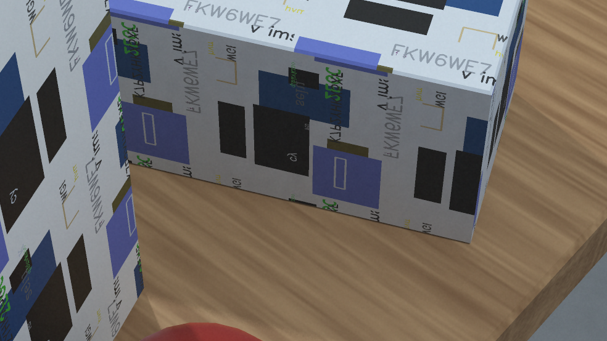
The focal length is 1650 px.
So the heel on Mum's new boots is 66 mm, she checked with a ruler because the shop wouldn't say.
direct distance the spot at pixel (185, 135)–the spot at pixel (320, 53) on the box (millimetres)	67
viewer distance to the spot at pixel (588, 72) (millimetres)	571
